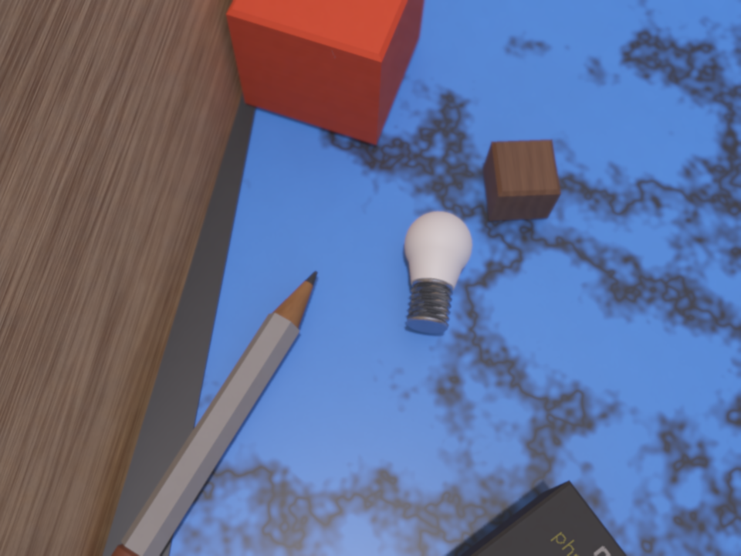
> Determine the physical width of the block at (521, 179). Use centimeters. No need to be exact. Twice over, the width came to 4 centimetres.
4 centimetres
